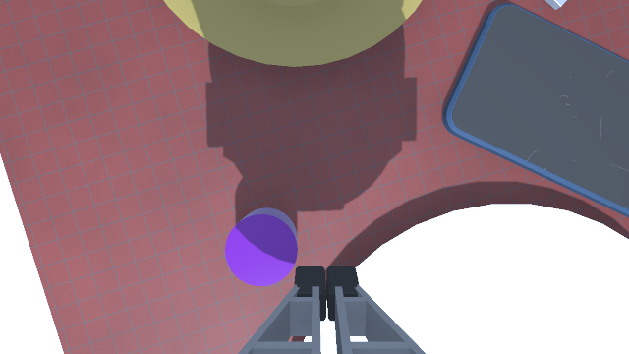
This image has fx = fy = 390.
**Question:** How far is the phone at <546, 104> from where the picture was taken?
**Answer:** 0.186 m.

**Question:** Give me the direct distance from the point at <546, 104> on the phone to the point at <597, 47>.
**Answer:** 0.037 m.

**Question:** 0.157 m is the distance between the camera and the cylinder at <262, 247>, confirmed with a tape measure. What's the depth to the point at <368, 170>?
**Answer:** 0.19 m.

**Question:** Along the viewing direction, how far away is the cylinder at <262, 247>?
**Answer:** 0.157 m.

